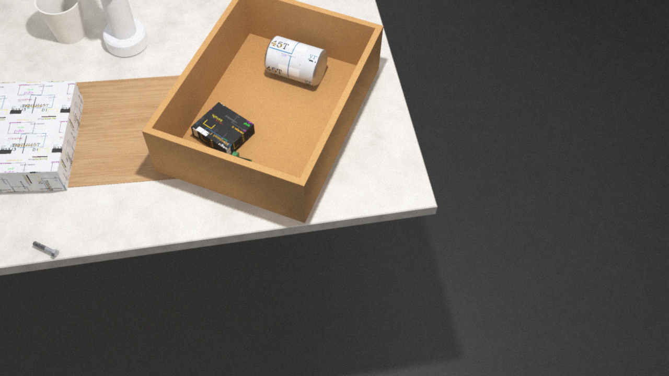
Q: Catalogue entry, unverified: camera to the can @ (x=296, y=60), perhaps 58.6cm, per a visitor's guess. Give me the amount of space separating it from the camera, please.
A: 135.9cm
